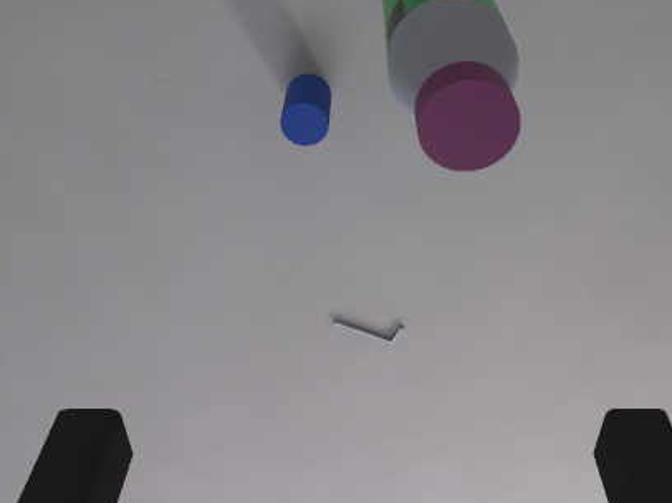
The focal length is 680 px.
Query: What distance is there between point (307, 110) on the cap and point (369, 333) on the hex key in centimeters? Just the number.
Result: 17
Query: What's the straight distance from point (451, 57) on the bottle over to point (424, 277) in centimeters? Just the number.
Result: 21
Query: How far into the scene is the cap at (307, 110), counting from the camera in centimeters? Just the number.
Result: 30
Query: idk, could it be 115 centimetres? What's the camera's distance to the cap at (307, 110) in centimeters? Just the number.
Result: 30
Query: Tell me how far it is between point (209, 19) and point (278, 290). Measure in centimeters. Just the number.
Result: 16
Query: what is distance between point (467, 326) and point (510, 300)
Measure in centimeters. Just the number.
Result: 3
